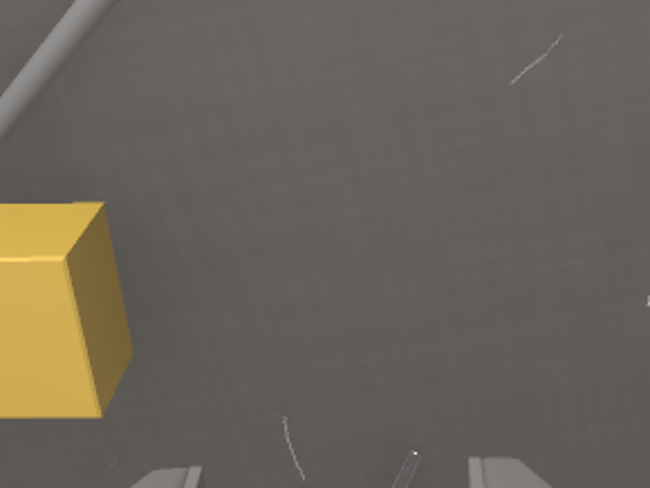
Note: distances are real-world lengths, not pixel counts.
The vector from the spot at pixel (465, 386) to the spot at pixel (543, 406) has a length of 19 mm.
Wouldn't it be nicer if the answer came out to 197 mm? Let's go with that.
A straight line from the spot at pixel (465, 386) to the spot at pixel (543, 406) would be 19 mm long.
